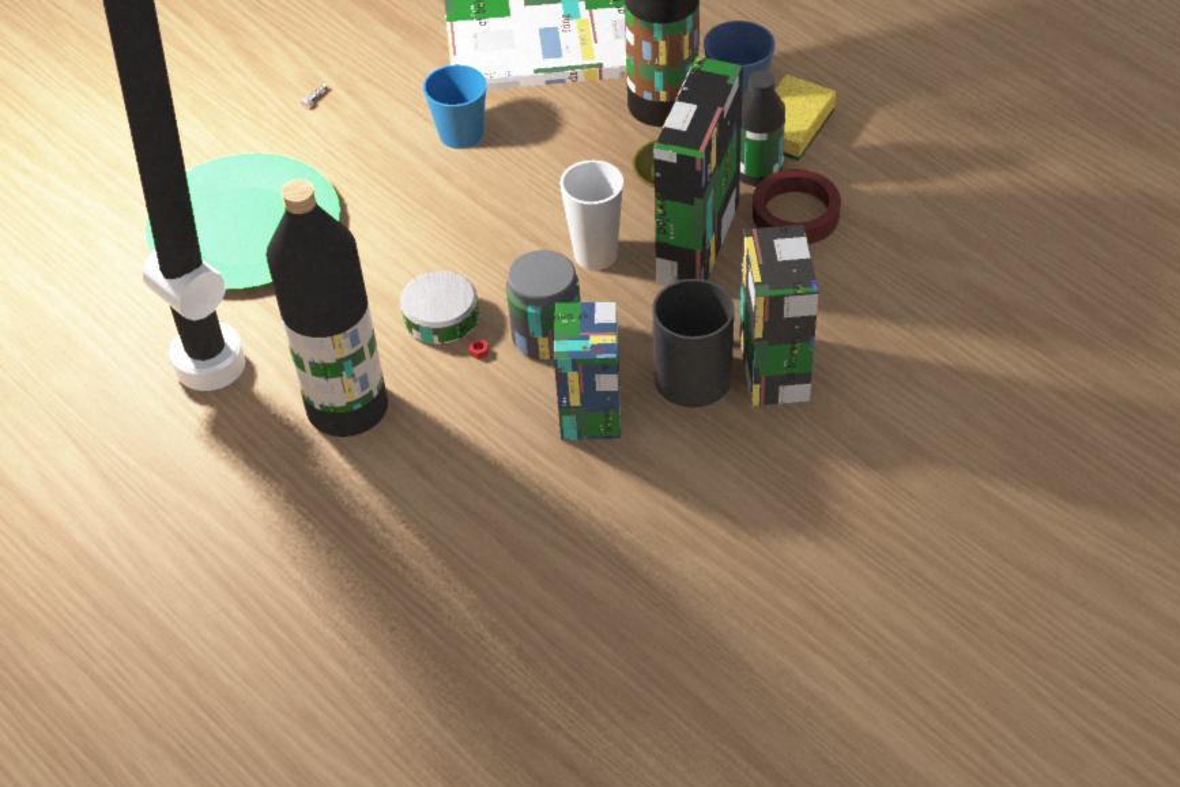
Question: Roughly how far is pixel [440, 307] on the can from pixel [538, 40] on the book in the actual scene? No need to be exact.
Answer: 48 cm.

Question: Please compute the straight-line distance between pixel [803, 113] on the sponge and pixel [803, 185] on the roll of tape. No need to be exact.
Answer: 11 cm.

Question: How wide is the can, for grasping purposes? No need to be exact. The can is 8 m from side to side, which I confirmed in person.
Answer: I think there's been a mix-up: it looks like 8 cm, not 8 m.

